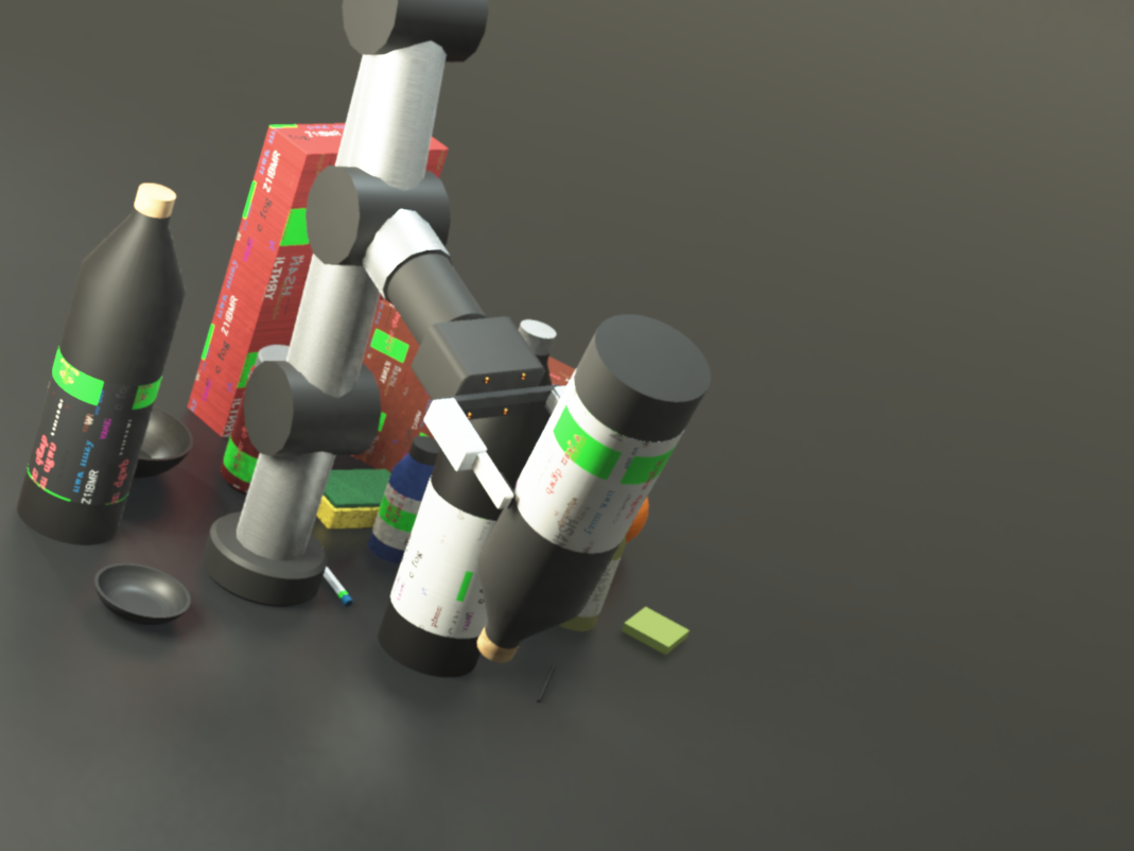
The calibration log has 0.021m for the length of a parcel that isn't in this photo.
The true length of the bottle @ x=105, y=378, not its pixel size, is 0.32m.
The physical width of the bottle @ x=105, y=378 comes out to 0.09m.
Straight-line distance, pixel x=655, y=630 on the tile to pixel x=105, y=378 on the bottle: 0.56m.
